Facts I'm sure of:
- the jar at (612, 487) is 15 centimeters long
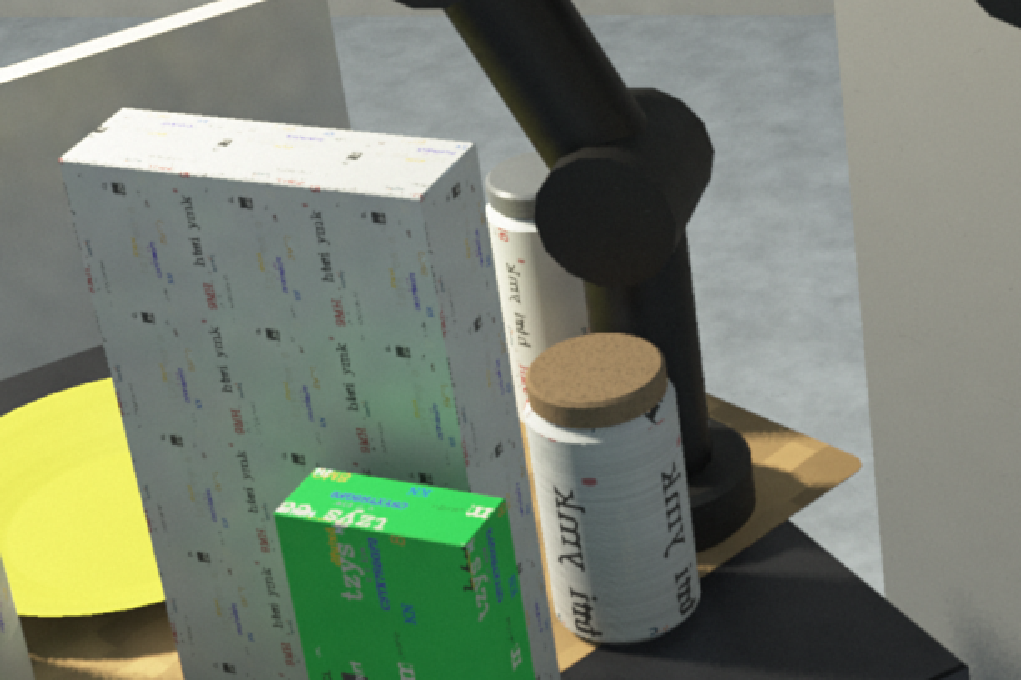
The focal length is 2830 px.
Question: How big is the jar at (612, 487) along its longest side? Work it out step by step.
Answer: Real size ≈ 15.0 cm (from the question)
There's nothing to calculate: the length is 15.0 cm.
